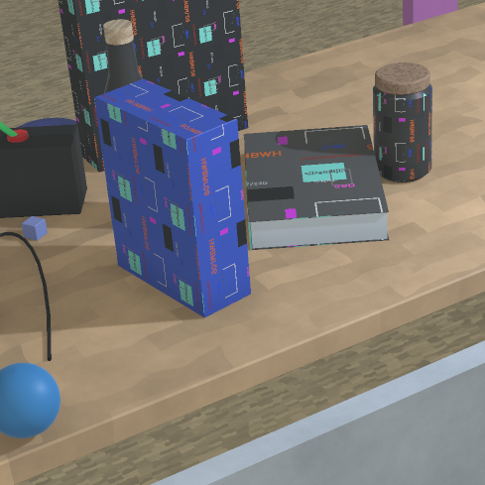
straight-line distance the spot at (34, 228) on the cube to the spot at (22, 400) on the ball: 37.7 centimeters
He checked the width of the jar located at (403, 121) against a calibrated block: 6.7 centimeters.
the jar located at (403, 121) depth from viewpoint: 147.2 centimeters
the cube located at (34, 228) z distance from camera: 145 centimeters
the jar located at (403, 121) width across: 6.7 centimeters
